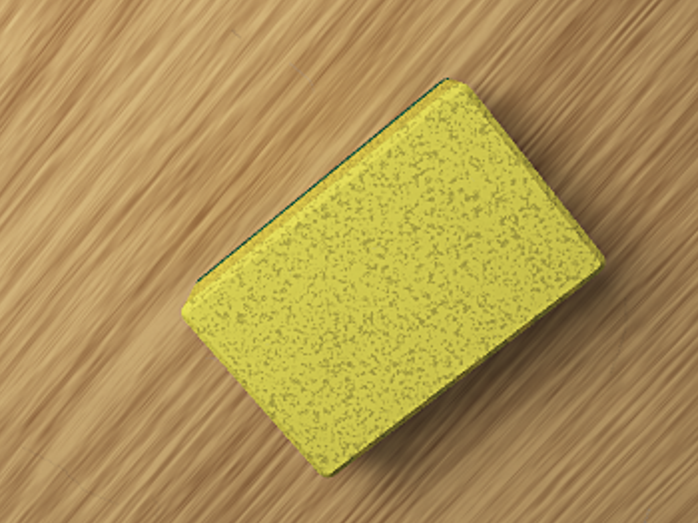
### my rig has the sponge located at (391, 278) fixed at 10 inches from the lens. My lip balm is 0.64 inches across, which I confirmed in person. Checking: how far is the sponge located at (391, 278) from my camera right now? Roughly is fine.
10 inches

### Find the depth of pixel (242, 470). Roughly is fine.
about 12 inches

